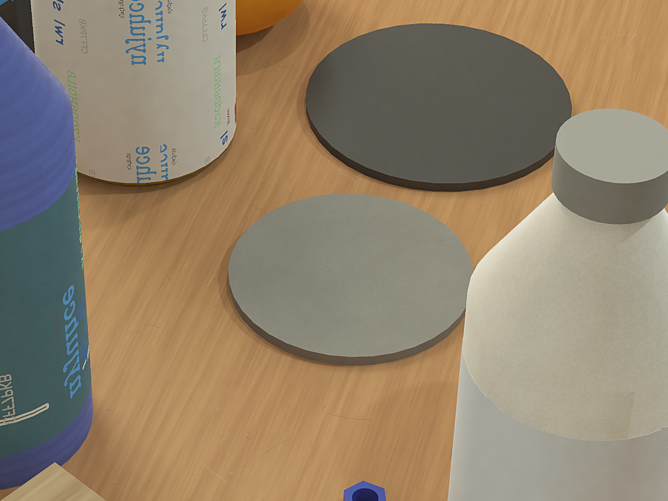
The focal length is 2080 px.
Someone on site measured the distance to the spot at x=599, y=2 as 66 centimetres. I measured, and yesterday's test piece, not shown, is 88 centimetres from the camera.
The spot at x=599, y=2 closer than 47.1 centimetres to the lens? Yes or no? No.
